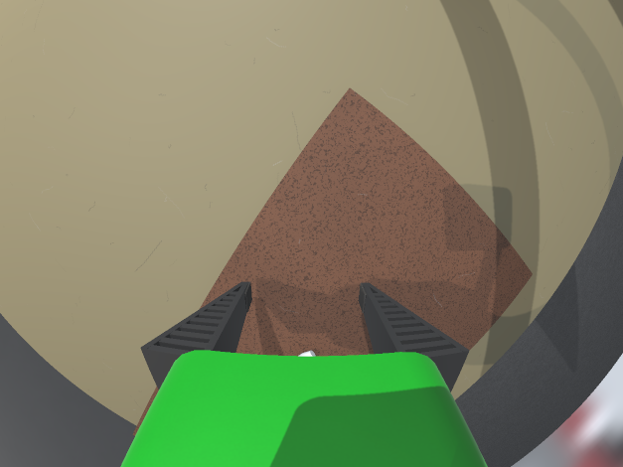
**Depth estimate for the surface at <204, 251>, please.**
Approximately 0.178 m.

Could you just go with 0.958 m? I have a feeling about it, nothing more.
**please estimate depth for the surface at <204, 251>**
Approximately 0.178 m.

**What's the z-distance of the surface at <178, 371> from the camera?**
Approximately 0.07 m.

